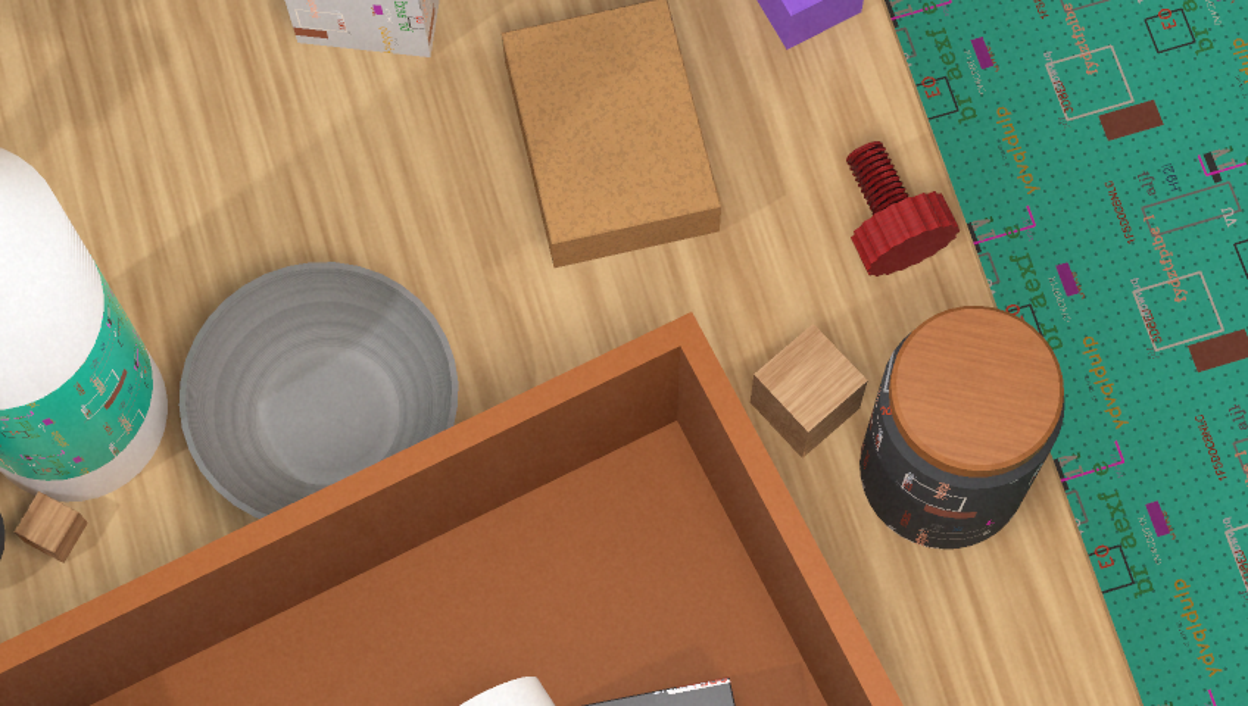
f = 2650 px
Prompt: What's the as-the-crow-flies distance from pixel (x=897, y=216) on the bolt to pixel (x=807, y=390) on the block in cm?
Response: Approximately 9.4 cm.

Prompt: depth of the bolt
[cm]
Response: Approximately 122.5 cm.

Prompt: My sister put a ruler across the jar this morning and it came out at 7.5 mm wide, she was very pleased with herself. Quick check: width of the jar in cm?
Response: That 7.5 mm doesn't fit this picture. I'd estimate 7.5 cm.

